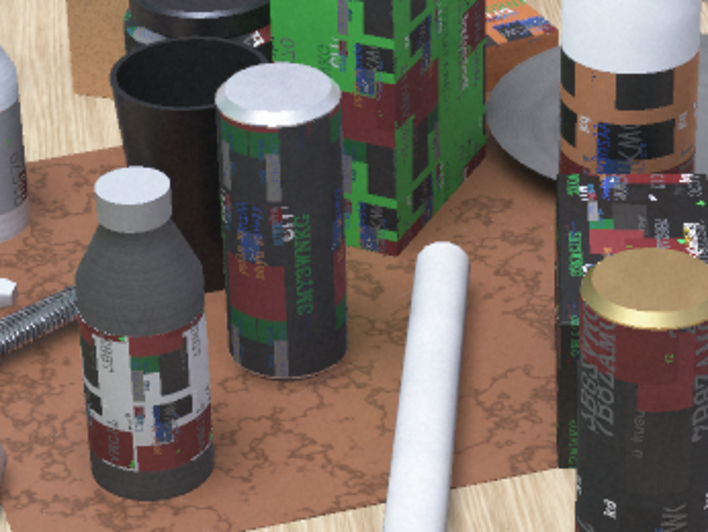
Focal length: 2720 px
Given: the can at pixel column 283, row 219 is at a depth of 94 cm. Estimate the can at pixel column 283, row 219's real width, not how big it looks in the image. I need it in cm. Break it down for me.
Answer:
Depth = 94.0 cm, as given
Endpoints: (222, 224), (344, 219)
Size in the image = sqrt((344 - 222)**2 + (224 - 219)**2) = 122 px
Actual size = depth * size in the image / focal length = 94.0 * 122 / 2720 = 4.2 cm
